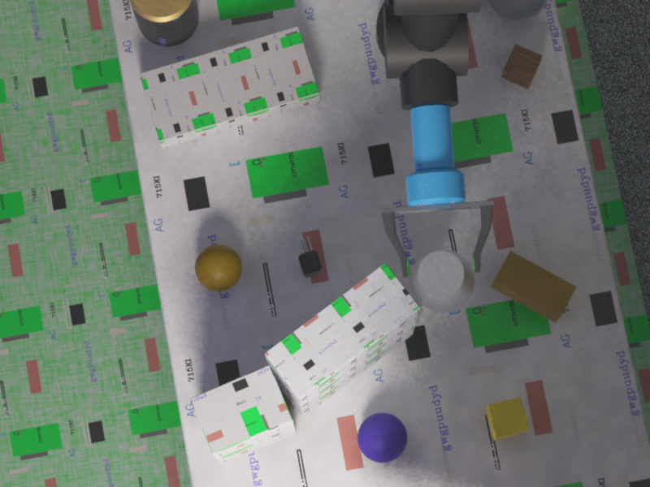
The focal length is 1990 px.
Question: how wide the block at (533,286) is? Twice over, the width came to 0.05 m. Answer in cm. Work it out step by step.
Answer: Physical span = 5.0 cm (your figure)
There's nothing to calculate: the width is 5.0 cm.
